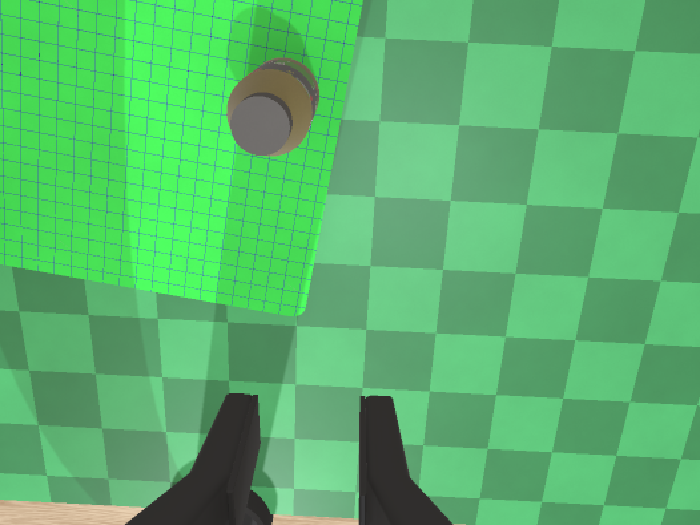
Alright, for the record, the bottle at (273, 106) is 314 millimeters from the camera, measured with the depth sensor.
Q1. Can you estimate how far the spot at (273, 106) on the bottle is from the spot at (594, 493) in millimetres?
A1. 427

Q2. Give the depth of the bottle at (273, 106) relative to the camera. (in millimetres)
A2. 314

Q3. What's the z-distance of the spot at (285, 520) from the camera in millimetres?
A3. 1705

